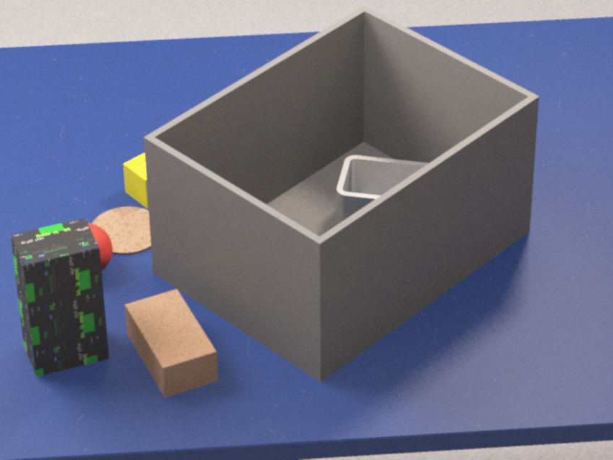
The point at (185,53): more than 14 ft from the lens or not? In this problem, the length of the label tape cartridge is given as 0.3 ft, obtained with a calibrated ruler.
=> no
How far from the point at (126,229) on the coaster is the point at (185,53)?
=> about 1.4 ft
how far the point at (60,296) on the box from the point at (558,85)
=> about 2.9 ft
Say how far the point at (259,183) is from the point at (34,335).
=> about 1.4 ft
